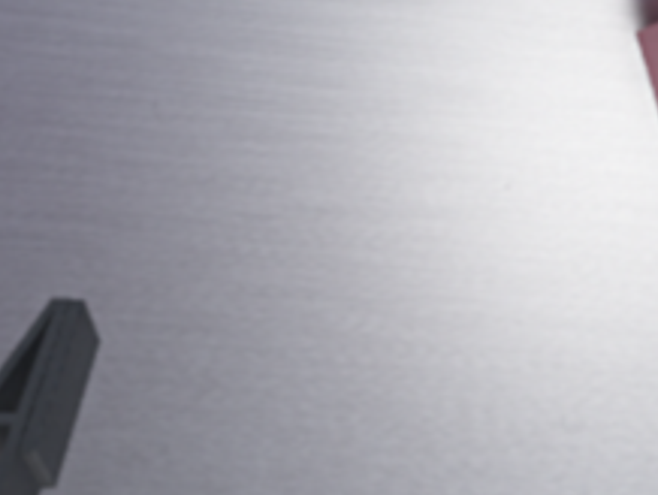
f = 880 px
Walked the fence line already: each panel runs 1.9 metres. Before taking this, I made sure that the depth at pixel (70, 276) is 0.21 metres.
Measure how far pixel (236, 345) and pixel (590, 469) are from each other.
0.12 metres
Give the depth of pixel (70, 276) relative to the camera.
0.21 metres
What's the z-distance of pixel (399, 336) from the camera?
0.22 metres
